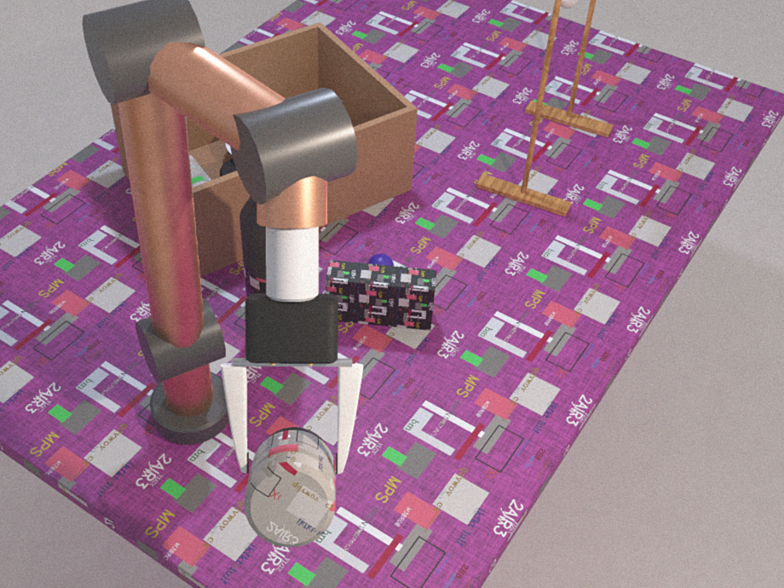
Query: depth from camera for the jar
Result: About 88.8 cm from the camera.
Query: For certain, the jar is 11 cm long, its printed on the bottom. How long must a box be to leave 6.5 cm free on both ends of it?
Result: That comes to 24 cm.
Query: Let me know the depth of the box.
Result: The depth is 134 cm.
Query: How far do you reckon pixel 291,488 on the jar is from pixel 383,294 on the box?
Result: It comes to 53.7 cm.
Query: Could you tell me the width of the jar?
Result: 7.4 cm
